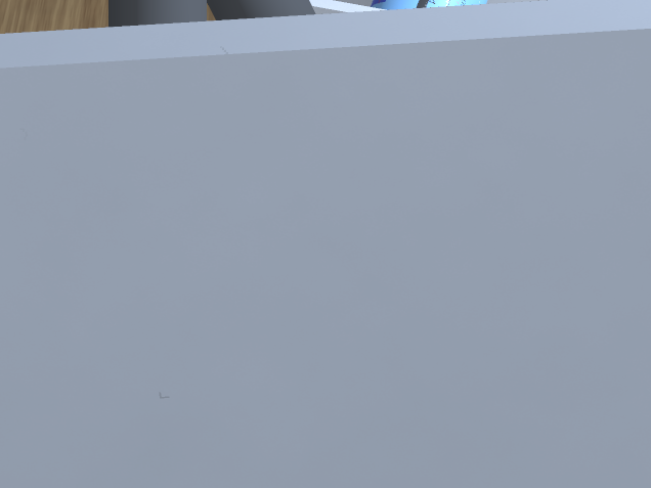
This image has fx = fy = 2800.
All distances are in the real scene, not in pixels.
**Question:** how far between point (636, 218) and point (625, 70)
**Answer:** 58 mm

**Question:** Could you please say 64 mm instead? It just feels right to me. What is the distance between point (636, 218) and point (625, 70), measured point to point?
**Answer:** 58 mm

